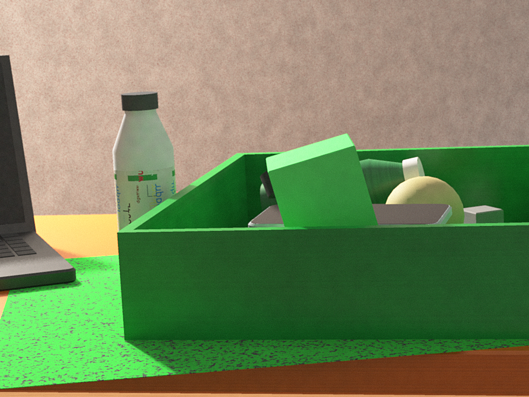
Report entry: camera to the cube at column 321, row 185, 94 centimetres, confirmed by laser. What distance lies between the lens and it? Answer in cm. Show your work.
Distance: about 94.0 cm (from the question)
No estimate is needed, so the answer is 94.0 cm.
